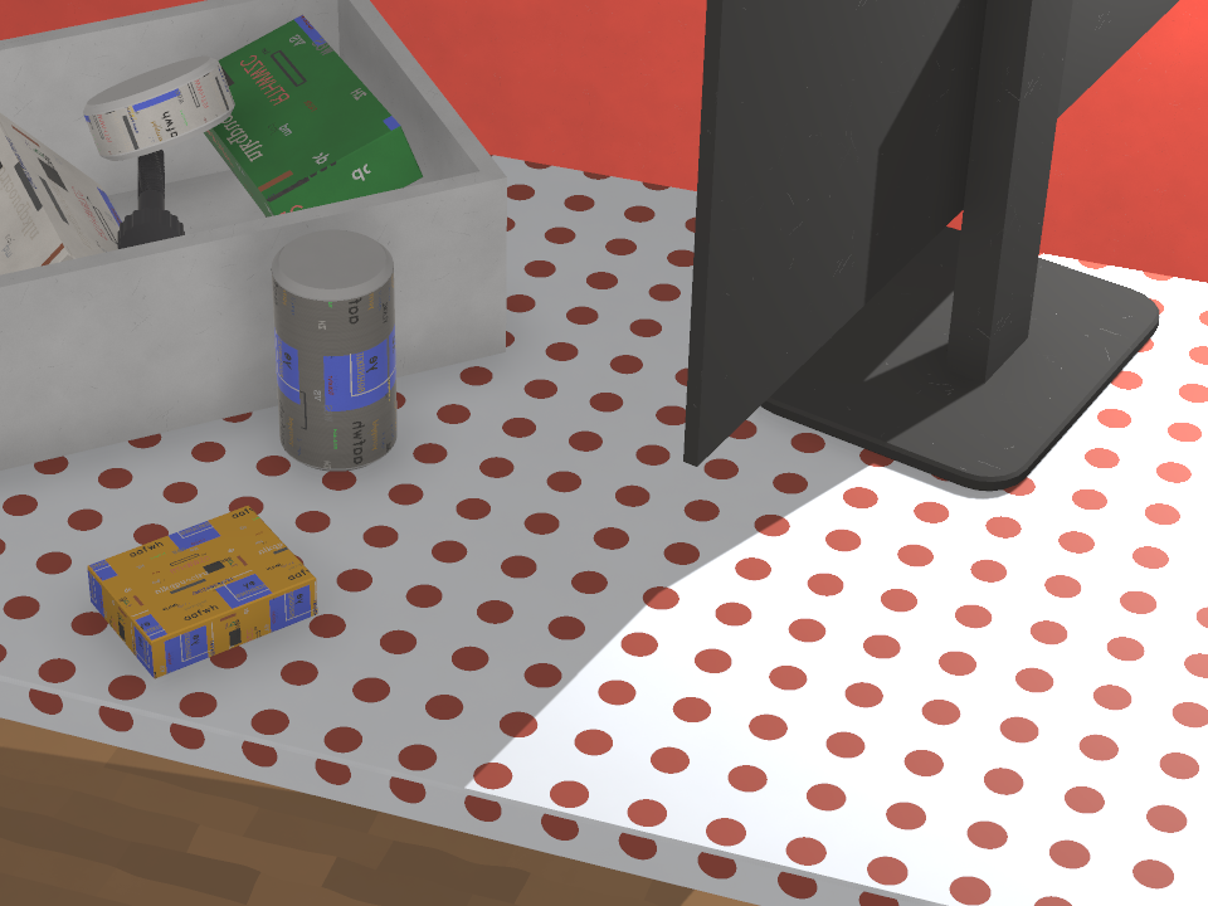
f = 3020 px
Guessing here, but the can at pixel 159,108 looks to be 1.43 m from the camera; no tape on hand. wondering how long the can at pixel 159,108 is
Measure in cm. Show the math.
Depth ~ 175.1 cm
Edges: (92, 133), (226, 83)
Apparent span = sqrt((226 - 92)**2 + (133 - 83)**2) = 143 px
True span = depth * apparent span / focal length = 175.1 * 143 / 3020 = 8.3 cm
